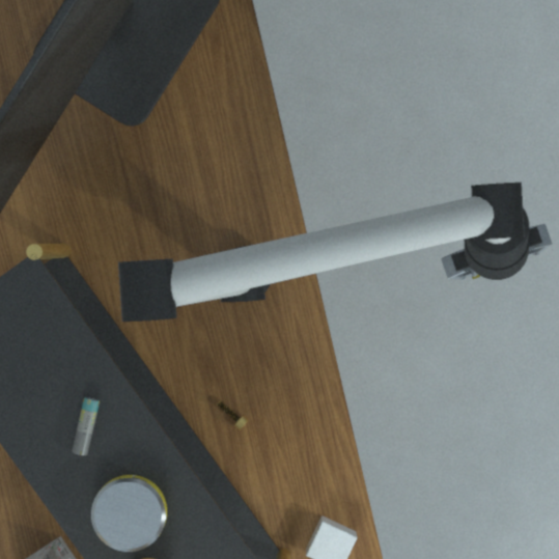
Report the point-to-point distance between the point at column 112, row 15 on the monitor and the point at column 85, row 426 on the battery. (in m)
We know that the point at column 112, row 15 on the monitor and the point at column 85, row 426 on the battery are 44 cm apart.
0.44 meters
